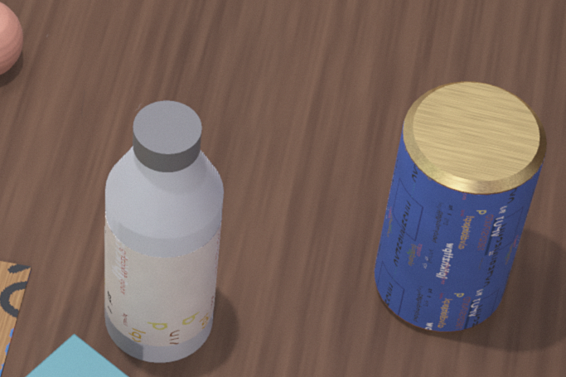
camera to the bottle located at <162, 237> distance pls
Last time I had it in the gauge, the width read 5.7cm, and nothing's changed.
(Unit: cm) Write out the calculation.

Actual span = 5.7 cm, as given
Edges: (105, 231), (219, 232)
Apparent span = sqrt((219 - 105)^2 + (232 - 231)^2) = 114 px
Focal length ≈ 1940 px
Depth = focal length * actual span / apparent span = 1940 * 5.7 / 114 = 97.0 cm
